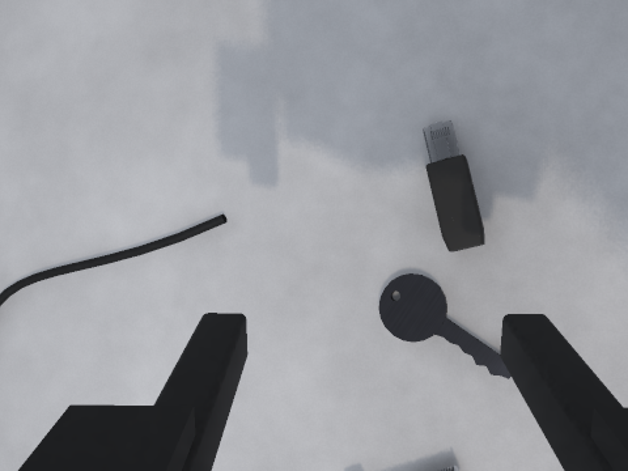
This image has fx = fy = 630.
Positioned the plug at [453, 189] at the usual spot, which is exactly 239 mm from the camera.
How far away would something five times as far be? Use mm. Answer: 1195 mm.
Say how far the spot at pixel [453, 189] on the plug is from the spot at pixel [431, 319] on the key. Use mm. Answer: 52 mm.
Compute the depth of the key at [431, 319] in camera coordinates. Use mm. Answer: 246 mm.
